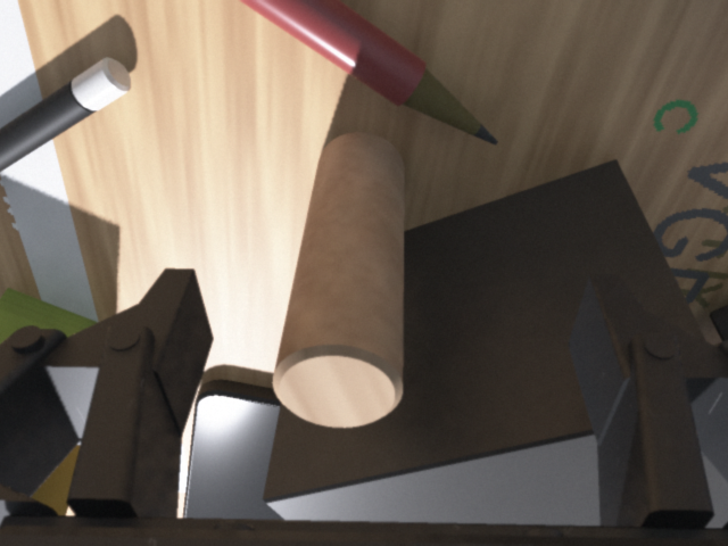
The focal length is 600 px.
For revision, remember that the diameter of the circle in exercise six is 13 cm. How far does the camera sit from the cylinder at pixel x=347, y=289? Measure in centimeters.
12.1

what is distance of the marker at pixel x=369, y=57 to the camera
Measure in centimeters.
14.3

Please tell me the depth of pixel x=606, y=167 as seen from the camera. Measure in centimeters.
16.9

